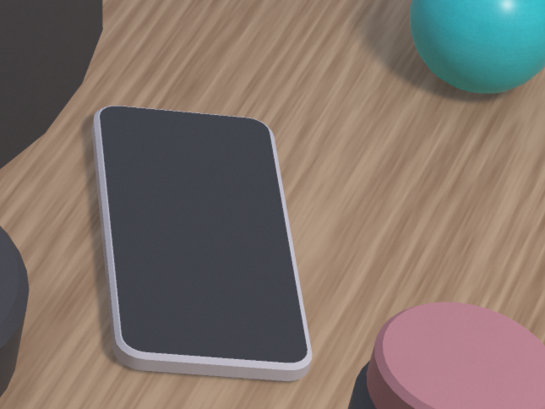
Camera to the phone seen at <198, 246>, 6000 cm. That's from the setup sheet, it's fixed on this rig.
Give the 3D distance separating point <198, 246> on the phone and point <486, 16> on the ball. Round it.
16 cm.

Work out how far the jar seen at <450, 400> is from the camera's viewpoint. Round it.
83 cm.

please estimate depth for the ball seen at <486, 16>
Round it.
112 cm.

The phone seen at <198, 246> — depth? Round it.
That 6000 cm doesn't fit this picture. I'd estimate 104 cm.

